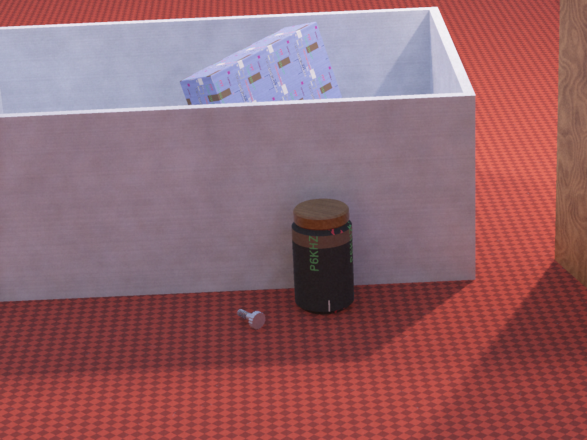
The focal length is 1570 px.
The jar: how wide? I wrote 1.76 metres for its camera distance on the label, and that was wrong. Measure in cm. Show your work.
Distance from the camera ≈ 170.8 cm
Edge pixels: (293, 257), (353, 255)
Span in pixels = √((353 − 293)² + (257 − 255)²) = 60 px
Real span = distance from the camera × span in pixels ÷ focal length = 170.8 × 60 ÷ 1570 = 6.5 cm
